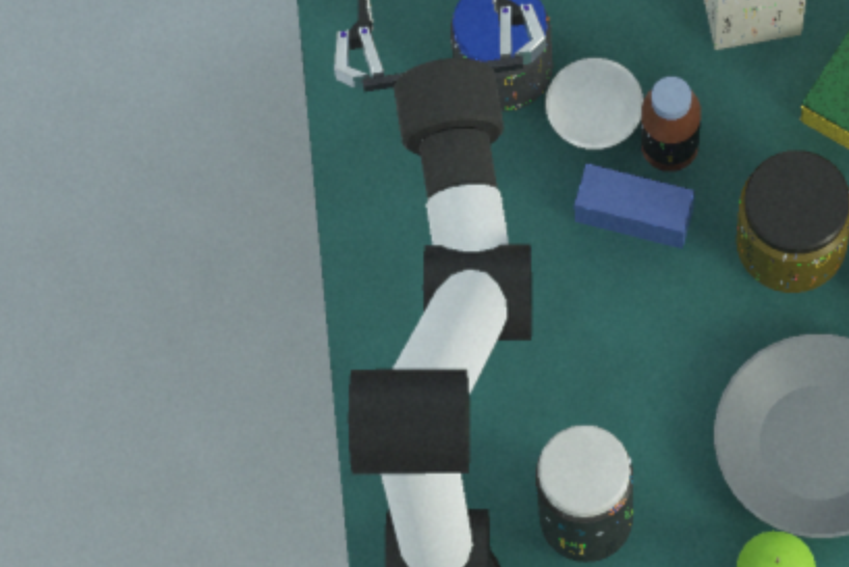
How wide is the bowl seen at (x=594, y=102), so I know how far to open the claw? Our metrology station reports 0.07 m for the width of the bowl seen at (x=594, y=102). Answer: 0.07 m
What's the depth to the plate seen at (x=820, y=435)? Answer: 2.37 m
